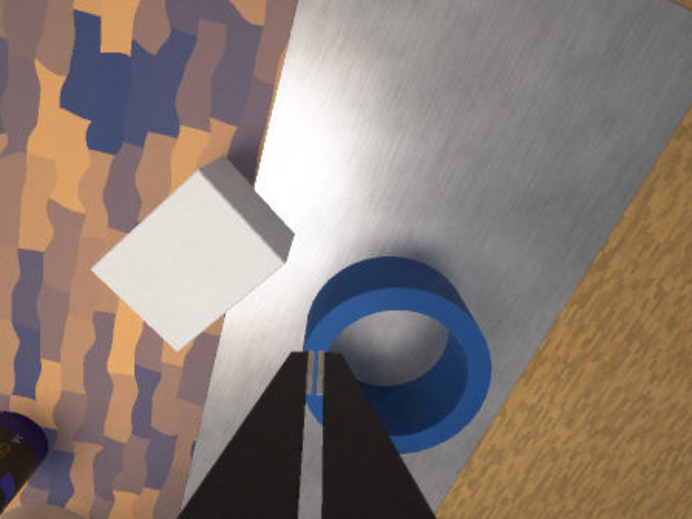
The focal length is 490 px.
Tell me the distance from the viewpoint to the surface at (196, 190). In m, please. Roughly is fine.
around 0.22 metres
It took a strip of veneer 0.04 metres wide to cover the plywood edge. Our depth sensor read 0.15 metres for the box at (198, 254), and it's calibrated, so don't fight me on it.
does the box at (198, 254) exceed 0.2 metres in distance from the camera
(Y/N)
N
